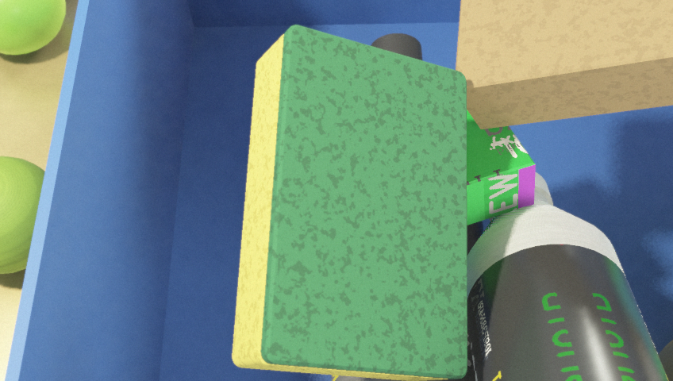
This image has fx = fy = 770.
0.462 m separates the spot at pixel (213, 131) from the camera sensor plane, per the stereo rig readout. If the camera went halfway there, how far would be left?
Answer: 0.231 m.
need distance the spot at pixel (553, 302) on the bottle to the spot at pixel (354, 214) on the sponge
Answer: 0.075 m.
